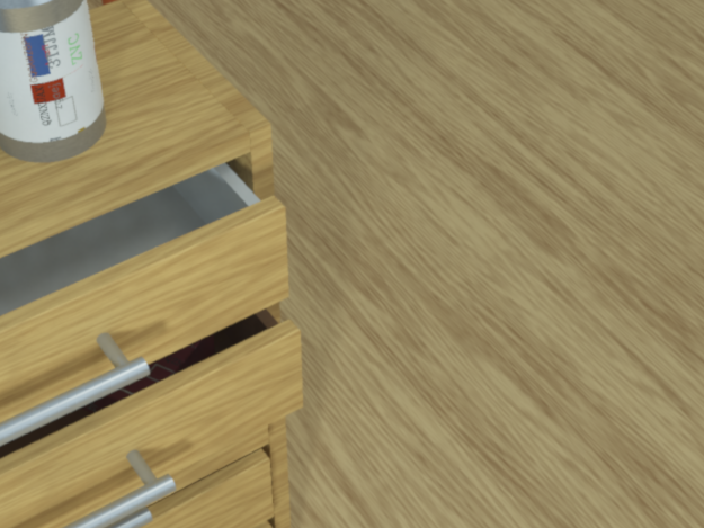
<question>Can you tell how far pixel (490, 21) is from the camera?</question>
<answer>1.647 metres.</answer>
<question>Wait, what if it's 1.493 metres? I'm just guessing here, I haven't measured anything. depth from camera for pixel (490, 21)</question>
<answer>1.647 metres.</answer>
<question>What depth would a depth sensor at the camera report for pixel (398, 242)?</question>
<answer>1.366 metres.</answer>
